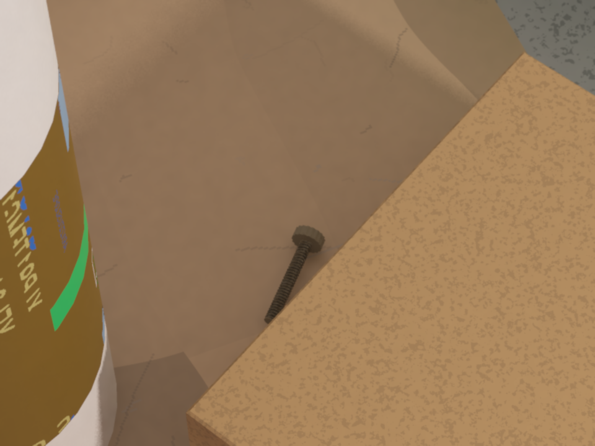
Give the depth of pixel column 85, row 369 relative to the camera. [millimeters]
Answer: 535 mm
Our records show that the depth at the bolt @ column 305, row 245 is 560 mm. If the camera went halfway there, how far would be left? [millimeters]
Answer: 280 mm
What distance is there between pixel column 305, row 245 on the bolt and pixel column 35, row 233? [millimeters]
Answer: 144 mm
